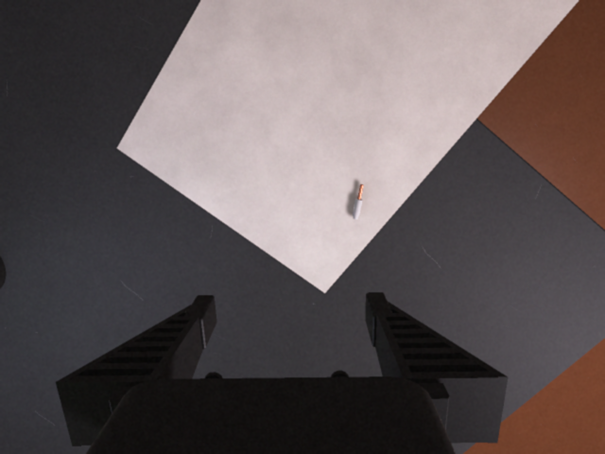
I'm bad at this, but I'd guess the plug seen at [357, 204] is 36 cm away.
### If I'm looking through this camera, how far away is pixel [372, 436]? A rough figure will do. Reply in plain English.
Pixel [372, 436] is at a depth of 7 cm.

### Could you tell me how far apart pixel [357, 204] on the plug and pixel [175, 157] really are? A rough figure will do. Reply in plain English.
Straight-line distance, pixel [357, 204] on the plug to pixel [175, 157]: 22 cm.

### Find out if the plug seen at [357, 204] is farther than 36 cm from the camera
Yes

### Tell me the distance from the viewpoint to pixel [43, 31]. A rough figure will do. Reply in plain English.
Seen from the camera, pixel [43, 31] lies at a depth of 40 cm.

